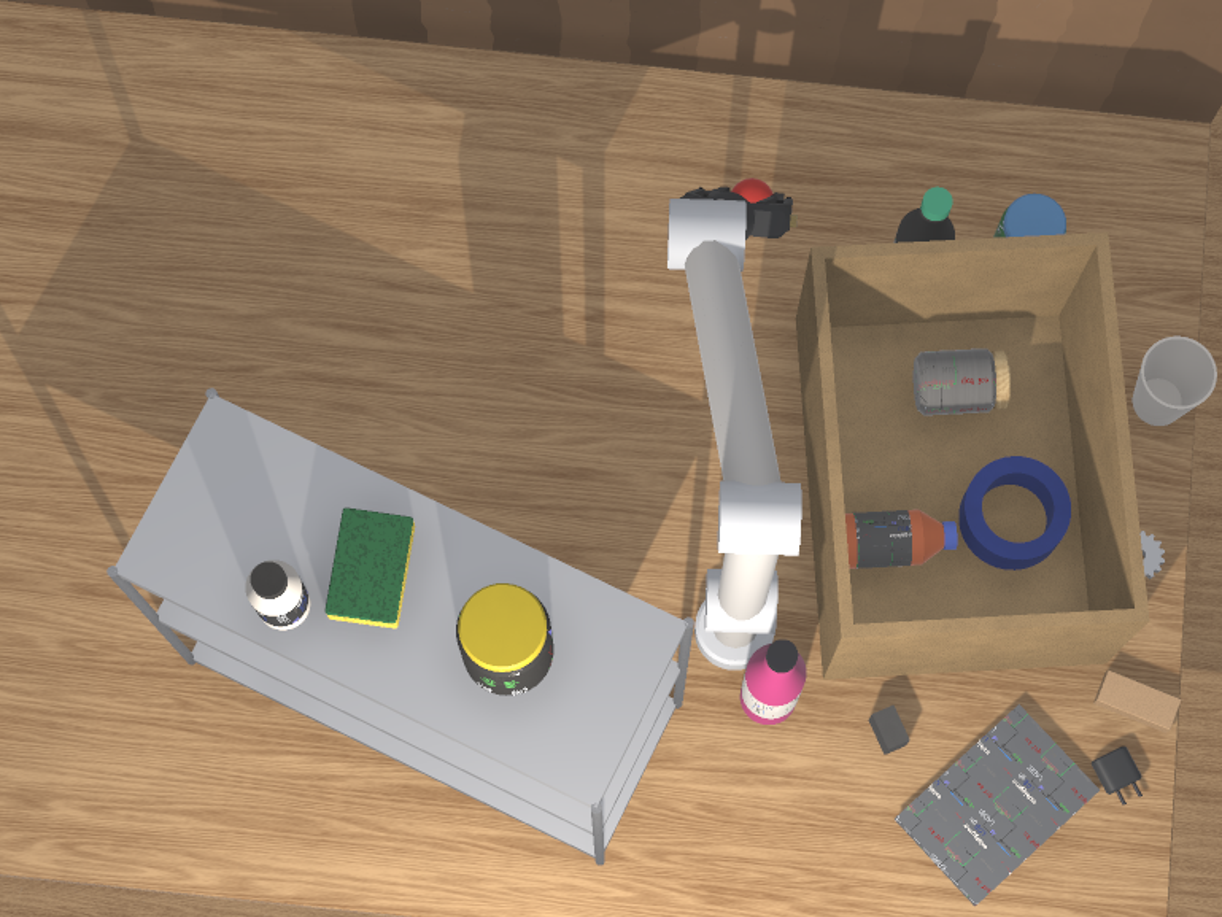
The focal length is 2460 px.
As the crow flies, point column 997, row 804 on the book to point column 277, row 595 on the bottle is 85 centimeters.
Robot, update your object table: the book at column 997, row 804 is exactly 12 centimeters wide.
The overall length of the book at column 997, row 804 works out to 18 centimeters.
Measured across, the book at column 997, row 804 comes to 12 centimeters.
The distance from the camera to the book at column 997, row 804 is 257 centimeters.
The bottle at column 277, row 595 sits 210 centimeters from the camera.
